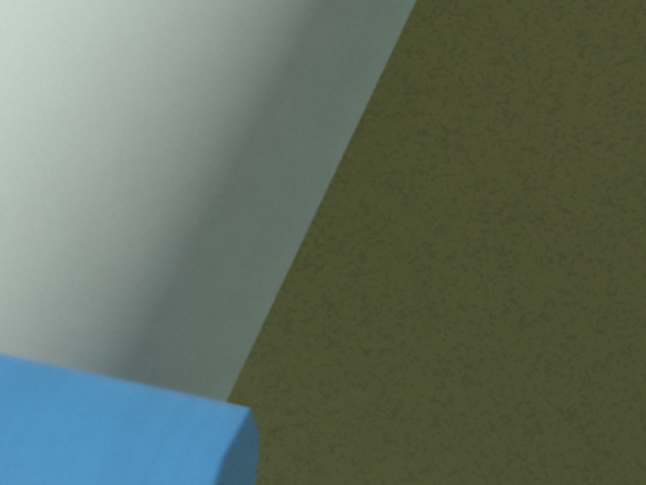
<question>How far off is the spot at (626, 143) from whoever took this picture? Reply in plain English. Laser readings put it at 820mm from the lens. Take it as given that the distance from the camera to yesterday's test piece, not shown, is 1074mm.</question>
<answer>Along the camera's viewing axis, the spot at (626, 143) is 820mm out.</answer>
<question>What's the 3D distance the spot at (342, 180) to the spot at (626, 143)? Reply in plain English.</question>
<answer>The direct distance between the spot at (342, 180) and the spot at (626, 143) works out to 85mm.</answer>
